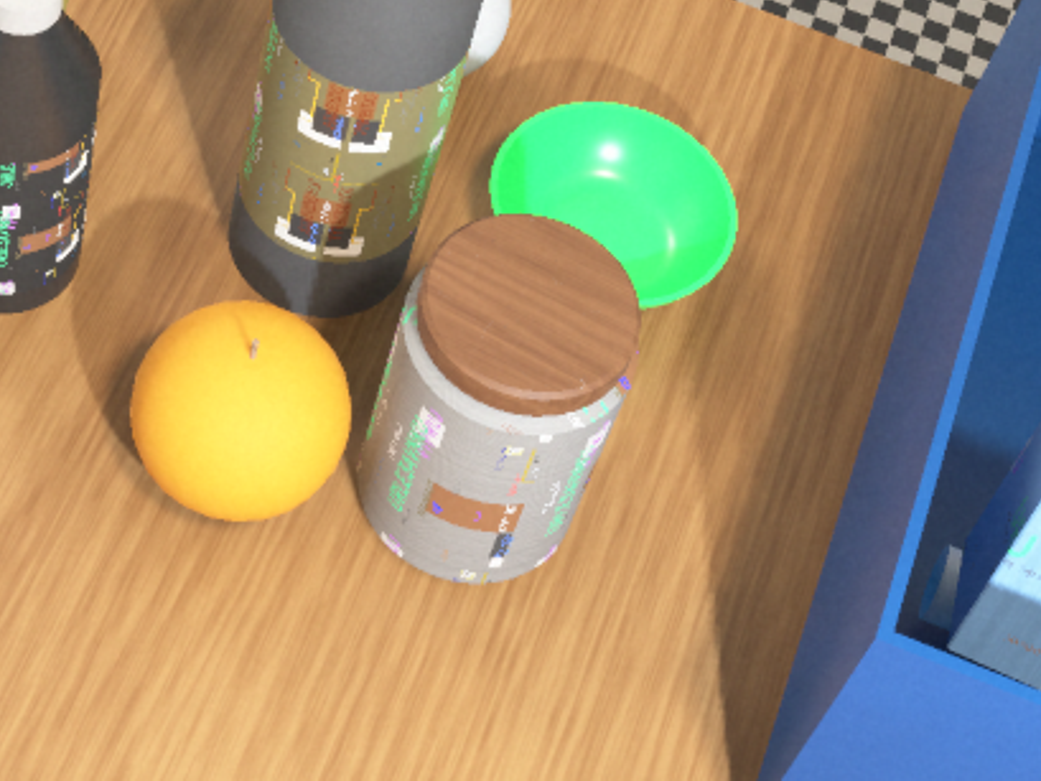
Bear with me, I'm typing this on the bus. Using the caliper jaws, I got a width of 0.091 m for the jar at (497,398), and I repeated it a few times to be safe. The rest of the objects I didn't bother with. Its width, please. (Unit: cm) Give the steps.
Real size ~ 9.1 cm (from the question)
No estimate is needed, so the answer is 9.1 cm.
